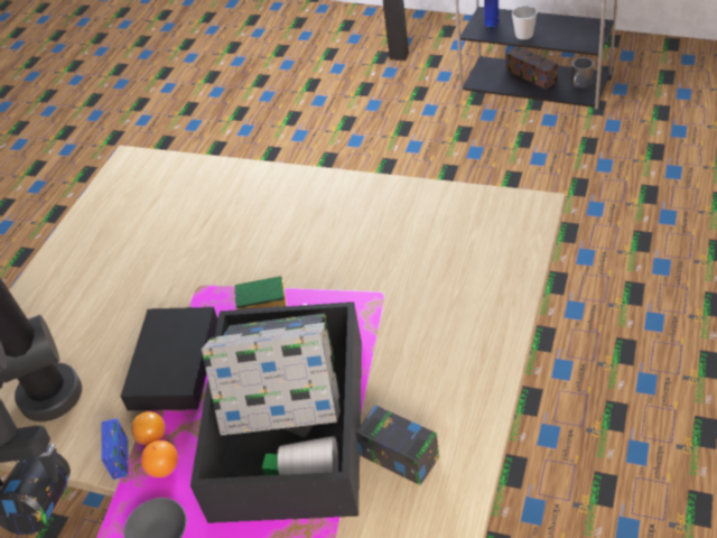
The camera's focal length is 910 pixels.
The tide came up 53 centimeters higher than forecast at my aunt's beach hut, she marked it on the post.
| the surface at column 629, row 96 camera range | 326 centimeters |
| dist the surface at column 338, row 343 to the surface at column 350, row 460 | 35 centimeters |
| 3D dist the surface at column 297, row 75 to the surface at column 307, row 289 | 189 centimeters |
